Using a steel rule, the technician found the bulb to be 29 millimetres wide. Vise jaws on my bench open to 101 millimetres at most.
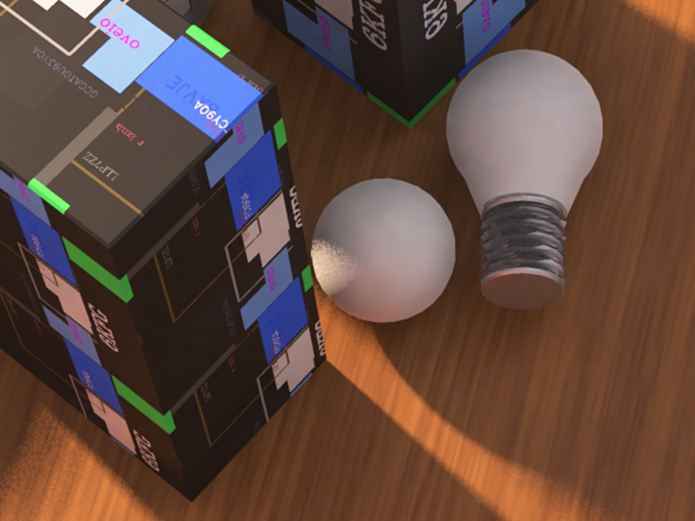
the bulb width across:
29 millimetres
